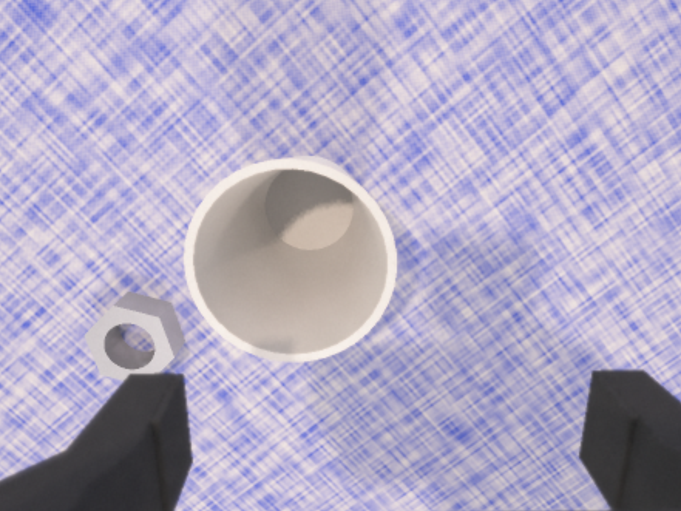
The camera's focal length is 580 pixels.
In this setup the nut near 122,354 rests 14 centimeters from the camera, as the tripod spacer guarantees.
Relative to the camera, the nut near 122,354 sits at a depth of 14 centimeters.
